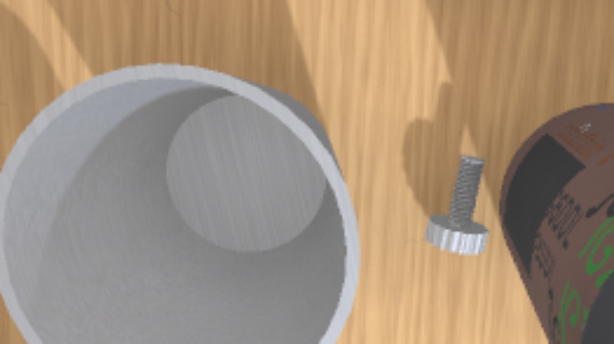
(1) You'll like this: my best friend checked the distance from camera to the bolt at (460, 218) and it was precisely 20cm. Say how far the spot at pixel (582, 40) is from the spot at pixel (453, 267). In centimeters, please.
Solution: 7.1cm
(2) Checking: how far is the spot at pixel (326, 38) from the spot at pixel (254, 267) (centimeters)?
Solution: It comes to 6.5cm.
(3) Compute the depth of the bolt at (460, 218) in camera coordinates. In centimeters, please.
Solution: 20cm, as you mentioned.
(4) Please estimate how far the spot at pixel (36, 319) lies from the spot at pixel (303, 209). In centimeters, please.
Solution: It comes to 7.9cm.
